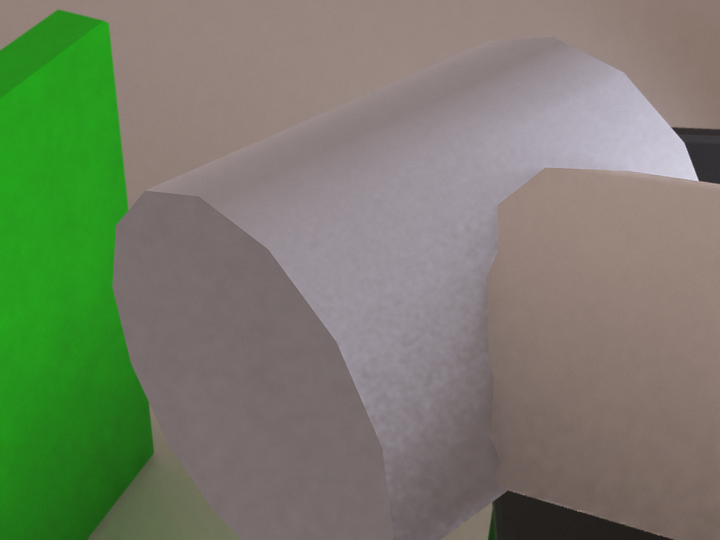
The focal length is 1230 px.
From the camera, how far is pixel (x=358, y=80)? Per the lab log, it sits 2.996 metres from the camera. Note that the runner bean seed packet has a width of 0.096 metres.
2.996 metres.
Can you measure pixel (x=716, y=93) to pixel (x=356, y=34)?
About 0.917 metres.
